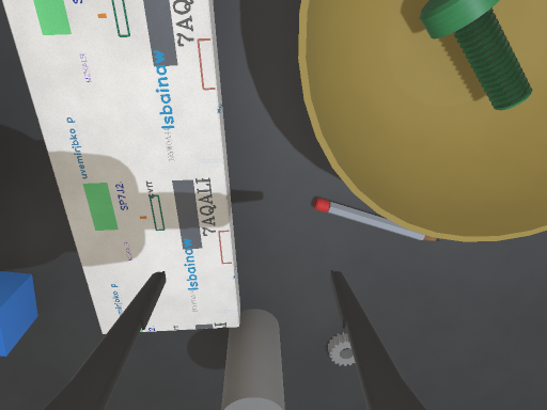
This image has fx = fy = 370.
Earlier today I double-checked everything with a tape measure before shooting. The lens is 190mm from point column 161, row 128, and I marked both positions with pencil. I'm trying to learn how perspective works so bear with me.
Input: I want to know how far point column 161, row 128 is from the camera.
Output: 190mm
